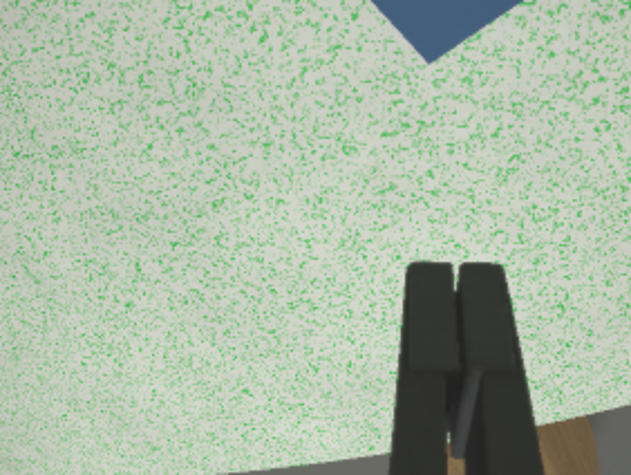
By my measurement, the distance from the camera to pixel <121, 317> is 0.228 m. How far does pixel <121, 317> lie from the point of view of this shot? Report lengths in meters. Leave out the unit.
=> 0.228
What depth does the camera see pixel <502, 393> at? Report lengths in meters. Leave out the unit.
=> 0.07
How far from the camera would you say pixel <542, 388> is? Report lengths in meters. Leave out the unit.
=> 0.22
